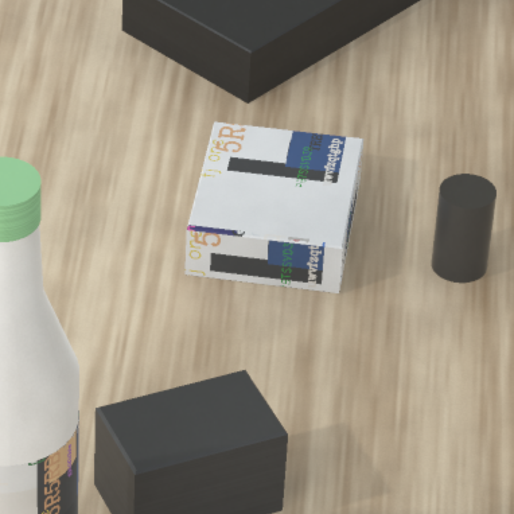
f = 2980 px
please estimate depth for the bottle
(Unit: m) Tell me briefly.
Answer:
The depth is 1.145 m.
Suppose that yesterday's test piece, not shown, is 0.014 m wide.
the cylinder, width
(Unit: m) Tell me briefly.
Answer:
Probably around 0.026 m.
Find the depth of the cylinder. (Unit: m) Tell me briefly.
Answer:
The depth is 1.394 m.
